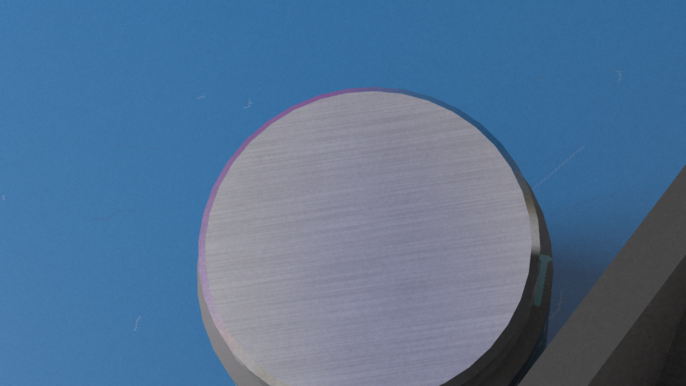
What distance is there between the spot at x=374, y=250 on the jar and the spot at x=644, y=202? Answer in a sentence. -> Taking depth into account, the spot at x=374, y=250 on the jar and the spot at x=644, y=202 are 0.154 metres apart.
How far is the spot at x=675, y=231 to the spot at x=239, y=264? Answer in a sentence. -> The direct distance between the spot at x=675, y=231 and the spot at x=239, y=264 works out to 0.105 metres.
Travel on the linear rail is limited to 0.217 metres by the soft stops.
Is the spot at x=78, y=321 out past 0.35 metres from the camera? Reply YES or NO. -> YES
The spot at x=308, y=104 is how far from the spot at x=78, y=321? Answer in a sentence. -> Taking depth into account, the spot at x=78, y=321 and the spot at x=308, y=104 are 0.151 metres apart.
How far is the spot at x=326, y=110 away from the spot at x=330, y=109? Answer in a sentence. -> The vector from the spot at x=326, y=110 to the spot at x=330, y=109 has a length of 0.001 metres.
